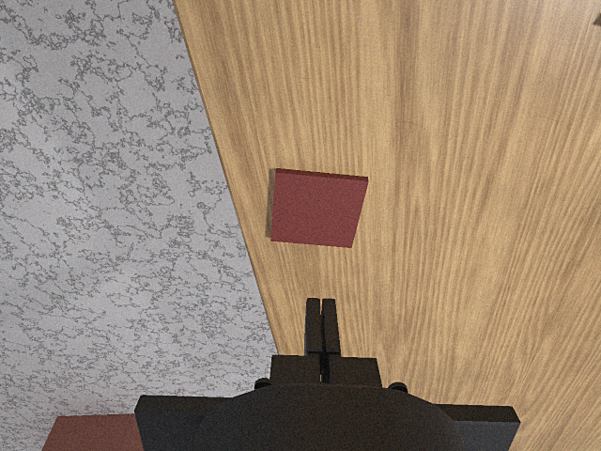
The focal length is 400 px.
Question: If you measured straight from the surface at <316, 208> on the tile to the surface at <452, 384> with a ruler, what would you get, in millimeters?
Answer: 245 millimetres

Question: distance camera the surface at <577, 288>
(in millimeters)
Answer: 280 millimetres

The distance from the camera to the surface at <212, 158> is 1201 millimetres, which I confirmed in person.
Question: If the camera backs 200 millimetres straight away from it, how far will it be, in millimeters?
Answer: 1401 millimetres

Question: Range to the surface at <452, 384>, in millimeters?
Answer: 370 millimetres

